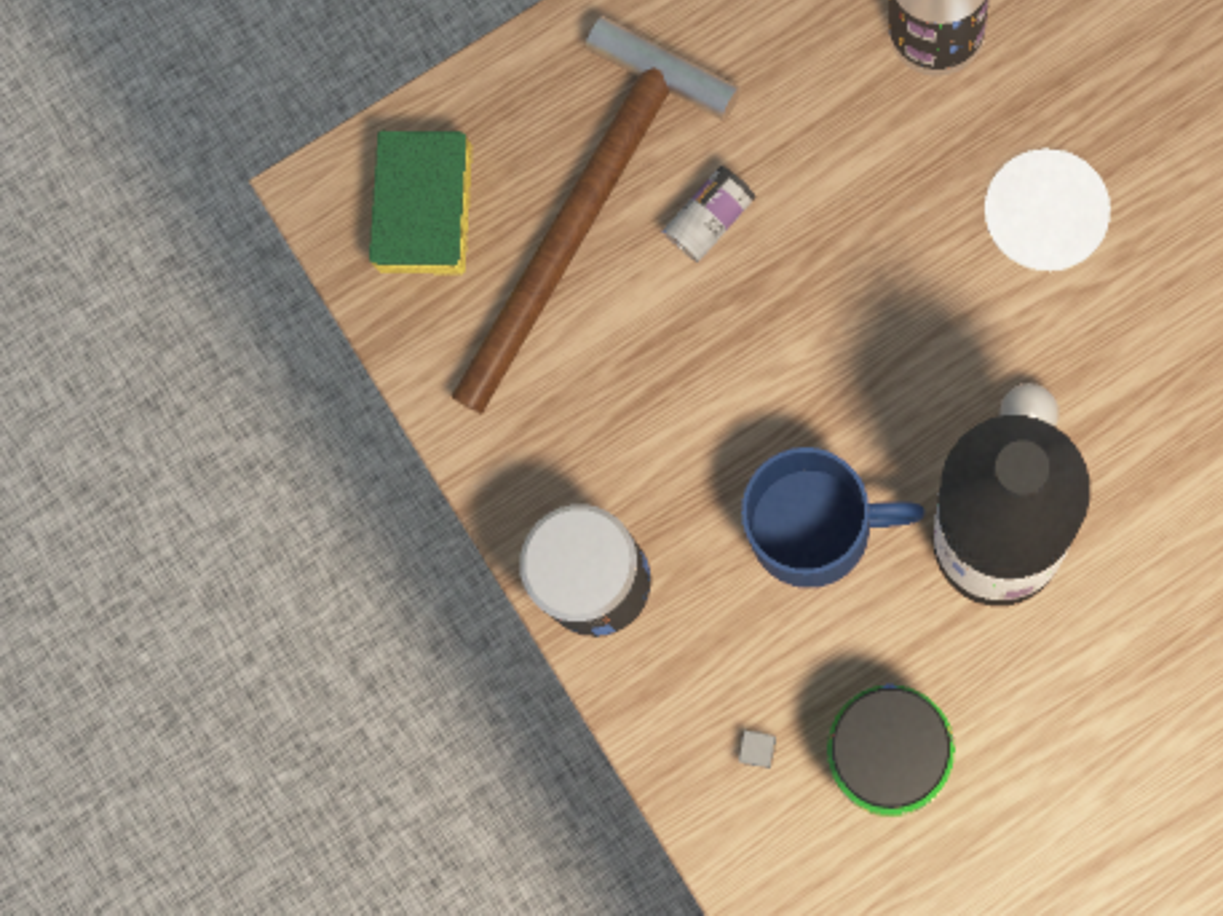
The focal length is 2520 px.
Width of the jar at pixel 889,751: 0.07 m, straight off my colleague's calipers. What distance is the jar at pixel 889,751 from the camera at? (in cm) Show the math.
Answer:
Real size = 7.0 cm, as given
Edges: (828, 751), (954, 751)
Size in pixels = 954 − 828 = 126 px
Depth = focal length × real size / size in pixels = 2520 × 7.0 / 126 = 140.0 cm
